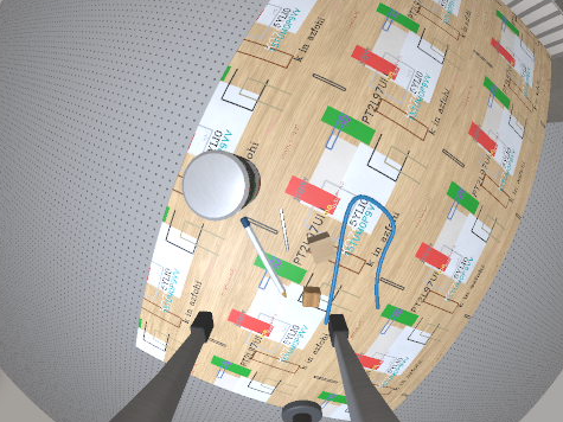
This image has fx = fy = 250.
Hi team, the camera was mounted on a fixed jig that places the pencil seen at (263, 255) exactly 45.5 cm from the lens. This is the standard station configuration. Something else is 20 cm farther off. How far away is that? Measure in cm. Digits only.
65.5
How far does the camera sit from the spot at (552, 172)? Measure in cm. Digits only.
122
